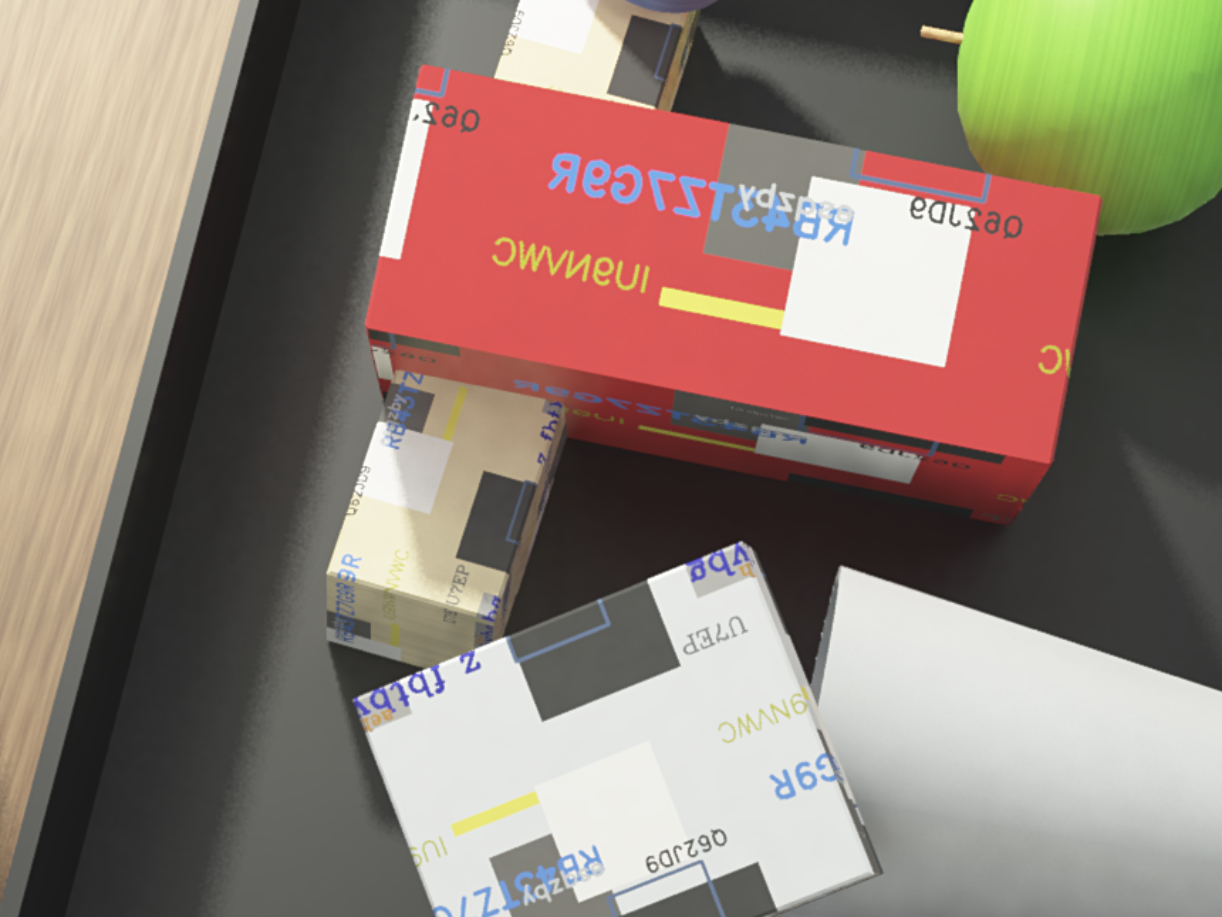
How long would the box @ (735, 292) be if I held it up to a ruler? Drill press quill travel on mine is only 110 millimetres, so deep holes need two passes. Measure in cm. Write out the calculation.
Distance from the camera ≈ 93.9 cm
Edges: (386, 230), (1071, 363)
Size in the image = √((1071 − 386)² + (363 − 230)²) = 698 px
Focal length ≈ 4170 px
Physical size = distance from the camera × size in the image / focal length = 93.9 × 698 / 4170 = 15.7 cm
